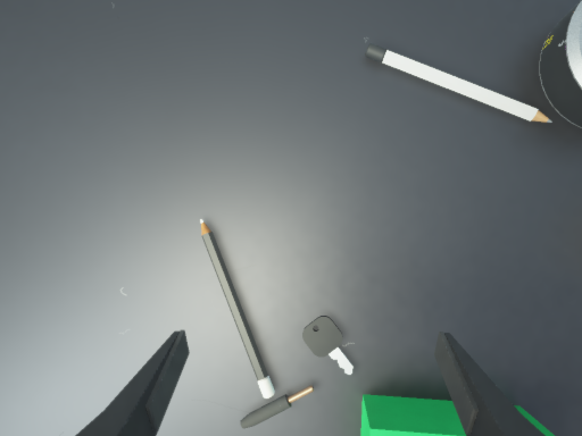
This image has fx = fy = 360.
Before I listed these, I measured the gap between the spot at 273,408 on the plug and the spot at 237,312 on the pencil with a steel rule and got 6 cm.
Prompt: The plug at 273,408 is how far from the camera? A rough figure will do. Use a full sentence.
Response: The plug at 273,408 has a depth from the camera of 21 cm.

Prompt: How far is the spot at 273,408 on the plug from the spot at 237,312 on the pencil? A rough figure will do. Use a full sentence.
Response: The vector from the spot at 273,408 on the plug to the spot at 237,312 on the pencil has a length of 6 cm.

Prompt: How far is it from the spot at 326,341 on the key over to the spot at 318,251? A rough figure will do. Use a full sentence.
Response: The straight-line distance between the spot at 326,341 on the key and the spot at 318,251 is 5 cm.

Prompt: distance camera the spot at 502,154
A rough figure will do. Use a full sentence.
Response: The camera sees the spot at 502,154 at a depth of 21 cm.

